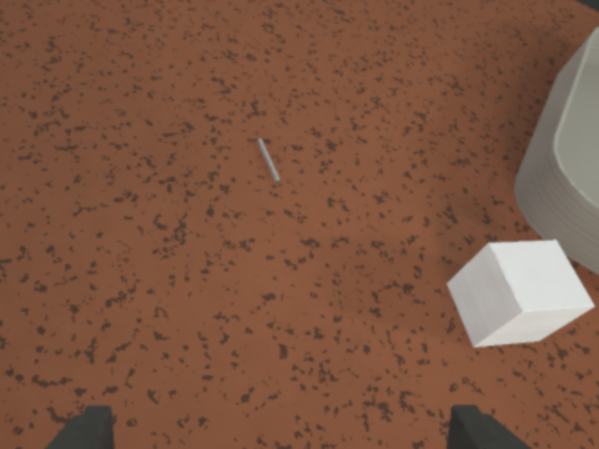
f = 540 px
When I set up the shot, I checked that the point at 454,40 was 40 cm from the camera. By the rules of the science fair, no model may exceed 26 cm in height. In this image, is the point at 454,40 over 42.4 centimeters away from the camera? no
